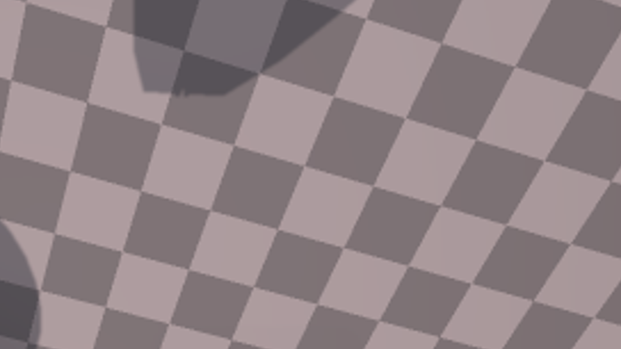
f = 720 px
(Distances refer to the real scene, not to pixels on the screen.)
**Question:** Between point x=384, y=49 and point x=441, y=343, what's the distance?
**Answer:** 3.1 inches.

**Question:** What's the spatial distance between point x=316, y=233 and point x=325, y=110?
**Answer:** 1.2 inches.

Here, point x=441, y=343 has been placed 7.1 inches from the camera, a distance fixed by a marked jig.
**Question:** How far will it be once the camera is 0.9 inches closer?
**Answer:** 6.2 inches.

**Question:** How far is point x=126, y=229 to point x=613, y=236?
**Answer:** 4.2 inches.

